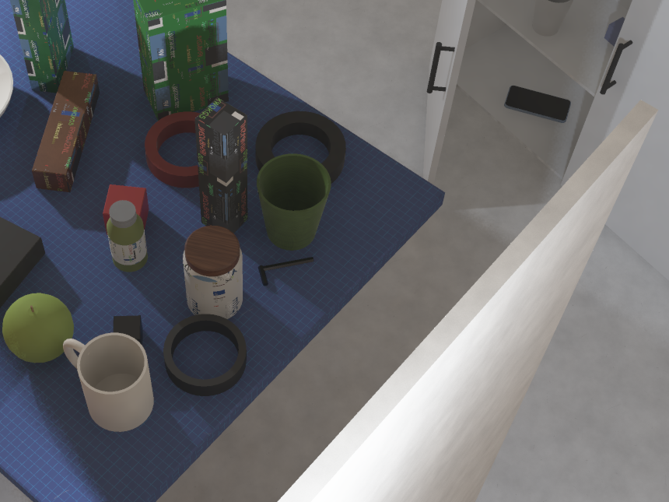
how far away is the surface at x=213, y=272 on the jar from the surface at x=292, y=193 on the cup 20.1 centimetres
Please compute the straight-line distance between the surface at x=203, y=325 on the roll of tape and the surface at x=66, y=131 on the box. 32.2 centimetres
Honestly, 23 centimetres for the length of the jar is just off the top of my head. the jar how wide 6.3 centimetres
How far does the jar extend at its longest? 10.3 centimetres
